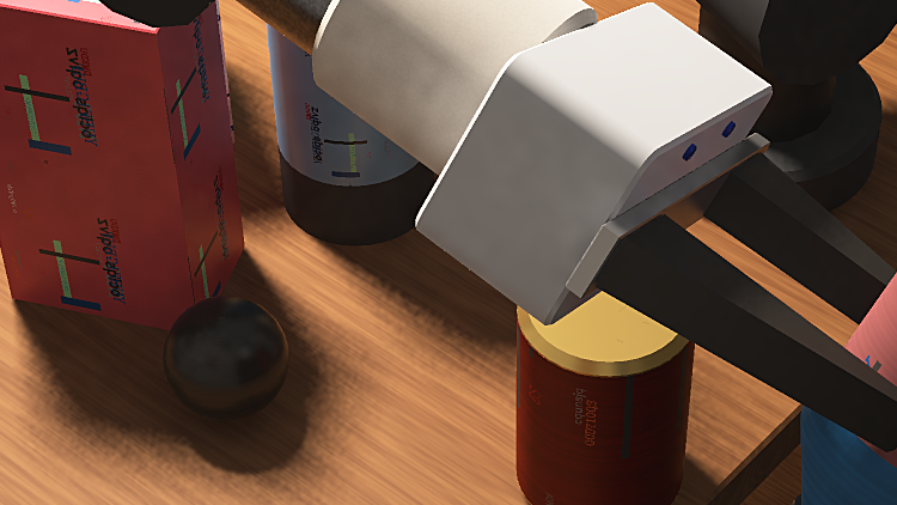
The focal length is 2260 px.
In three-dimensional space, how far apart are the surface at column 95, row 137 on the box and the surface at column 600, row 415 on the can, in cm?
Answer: 25.6 centimetres
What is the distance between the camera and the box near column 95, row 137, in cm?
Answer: 98.8 centimetres
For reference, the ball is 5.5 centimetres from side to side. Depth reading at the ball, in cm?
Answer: 98.4 centimetres
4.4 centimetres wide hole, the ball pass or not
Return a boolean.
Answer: false
